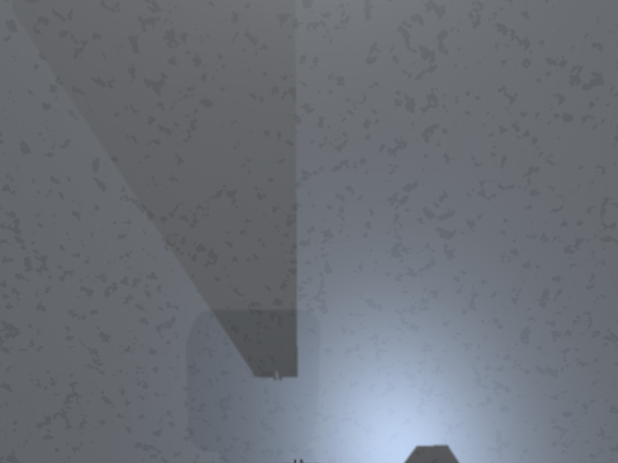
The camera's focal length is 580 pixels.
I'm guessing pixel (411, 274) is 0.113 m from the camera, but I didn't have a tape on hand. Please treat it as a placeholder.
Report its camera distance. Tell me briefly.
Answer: Roughly 0.155 m from the viewpoint.
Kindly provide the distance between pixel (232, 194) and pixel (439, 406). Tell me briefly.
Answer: It's about 0.086 m.
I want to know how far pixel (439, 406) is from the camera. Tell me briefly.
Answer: 0.168 m.
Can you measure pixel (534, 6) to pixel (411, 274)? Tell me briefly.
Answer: That's roughly 0.07 m.
